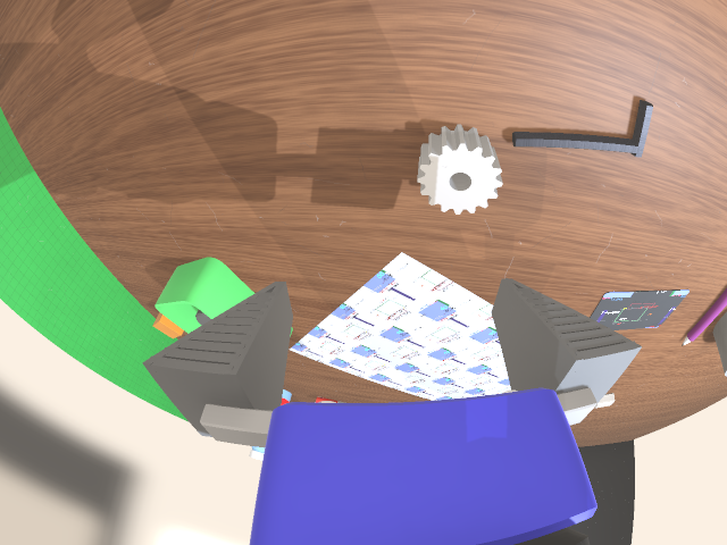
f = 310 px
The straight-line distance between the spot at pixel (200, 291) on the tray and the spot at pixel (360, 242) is 11.8 cm.
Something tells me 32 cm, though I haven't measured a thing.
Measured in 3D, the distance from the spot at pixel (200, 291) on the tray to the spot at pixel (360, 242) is 11.8 cm.
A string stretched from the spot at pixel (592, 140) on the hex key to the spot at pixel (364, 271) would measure 14.4 cm.
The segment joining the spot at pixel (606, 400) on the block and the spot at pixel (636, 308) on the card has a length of 23.8 cm.
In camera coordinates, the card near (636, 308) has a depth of 16.2 cm.
